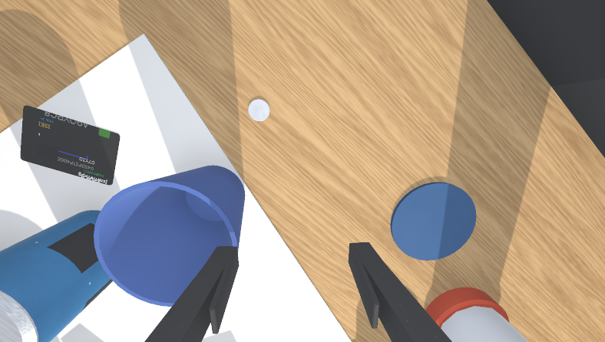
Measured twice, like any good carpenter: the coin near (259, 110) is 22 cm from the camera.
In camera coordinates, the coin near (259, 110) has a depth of 22 cm.
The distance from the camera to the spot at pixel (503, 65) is 22.4 cm.
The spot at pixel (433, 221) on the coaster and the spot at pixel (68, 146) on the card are 37.1 cm apart.
